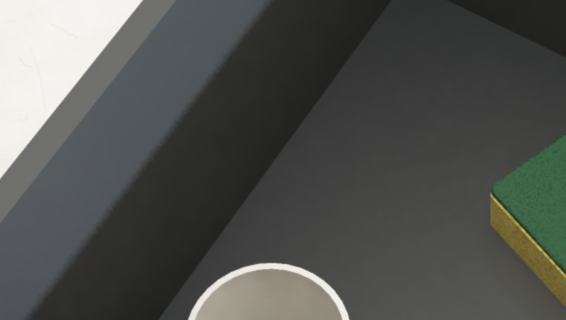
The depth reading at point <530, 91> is 110 cm.
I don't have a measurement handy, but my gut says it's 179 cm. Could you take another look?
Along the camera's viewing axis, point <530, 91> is 110 cm out.
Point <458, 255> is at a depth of 105 cm.
